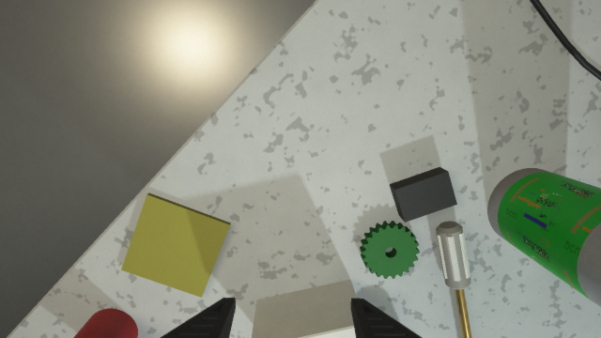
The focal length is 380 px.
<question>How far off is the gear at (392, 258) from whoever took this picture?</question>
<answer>Roughly 0.294 m from the viewpoint.</answer>
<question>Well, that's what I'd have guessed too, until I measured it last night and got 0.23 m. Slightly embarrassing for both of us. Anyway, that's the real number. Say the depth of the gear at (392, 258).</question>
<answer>0.23 m, as you mentioned.</answer>
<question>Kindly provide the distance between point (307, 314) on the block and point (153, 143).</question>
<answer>I get 0.757 m.</answer>
